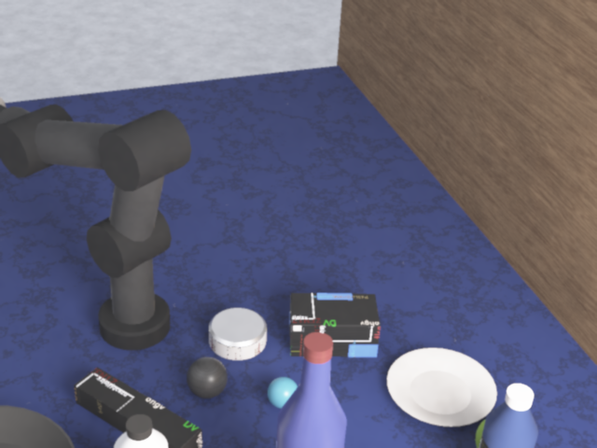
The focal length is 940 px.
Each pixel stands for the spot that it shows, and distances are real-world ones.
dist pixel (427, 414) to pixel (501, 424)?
0.204 m or so.
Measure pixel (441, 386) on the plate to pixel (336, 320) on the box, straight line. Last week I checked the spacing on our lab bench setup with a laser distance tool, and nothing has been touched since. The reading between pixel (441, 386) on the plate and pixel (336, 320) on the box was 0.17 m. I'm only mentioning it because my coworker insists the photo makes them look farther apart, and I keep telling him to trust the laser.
It's 0.17 m.
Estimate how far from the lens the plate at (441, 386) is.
The depth is 1.288 m.
